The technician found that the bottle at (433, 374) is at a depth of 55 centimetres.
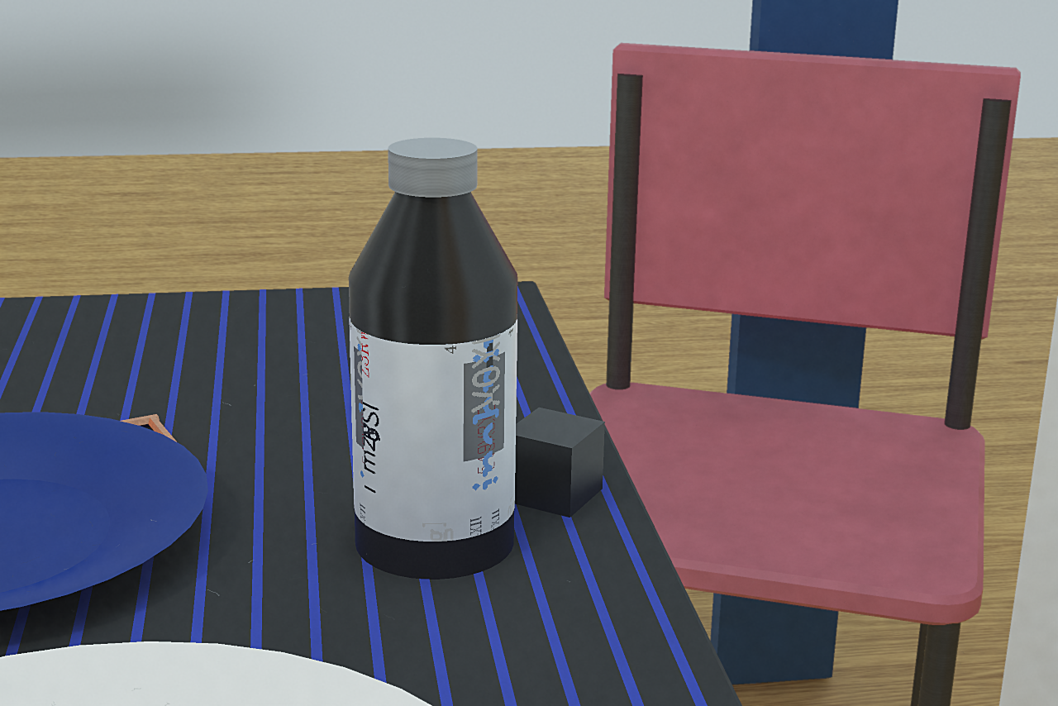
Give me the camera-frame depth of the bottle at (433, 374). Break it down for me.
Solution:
Depth = 55.0 cm (given)
Answer: 55.0 cm
